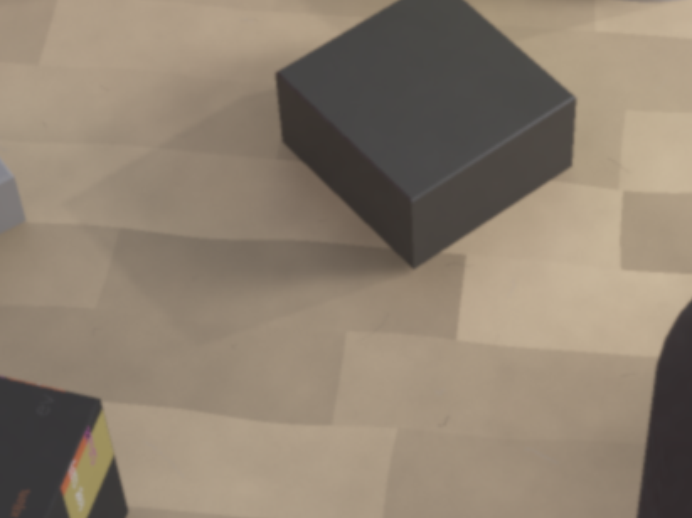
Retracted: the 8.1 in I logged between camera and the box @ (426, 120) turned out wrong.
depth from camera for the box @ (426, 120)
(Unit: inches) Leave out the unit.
29.8

